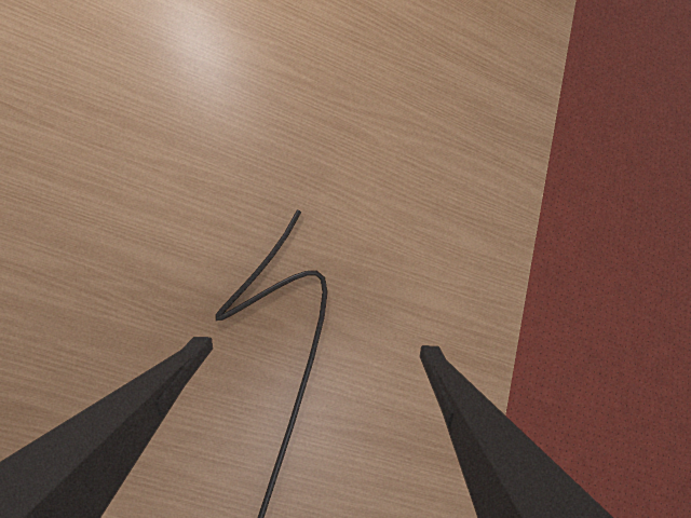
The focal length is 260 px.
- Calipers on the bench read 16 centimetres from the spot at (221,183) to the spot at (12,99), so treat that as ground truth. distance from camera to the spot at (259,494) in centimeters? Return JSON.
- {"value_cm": 18.7}
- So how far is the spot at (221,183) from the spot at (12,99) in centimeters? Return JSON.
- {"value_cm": 16}
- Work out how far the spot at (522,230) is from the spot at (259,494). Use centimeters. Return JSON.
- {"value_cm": 31.9}
